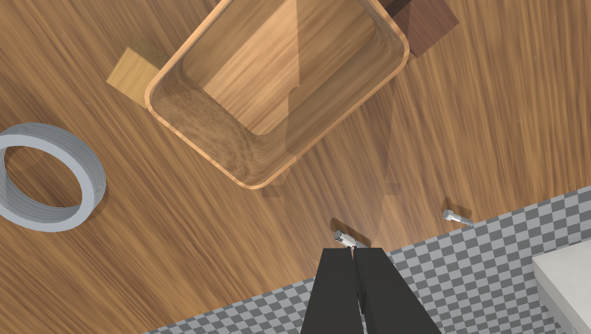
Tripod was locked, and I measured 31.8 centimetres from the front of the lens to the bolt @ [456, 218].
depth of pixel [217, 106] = 26.2 centimetres
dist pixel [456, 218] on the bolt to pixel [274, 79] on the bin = 19.3 centimetres
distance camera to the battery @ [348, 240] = 32.5 centimetres
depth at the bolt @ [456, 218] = 31.8 centimetres
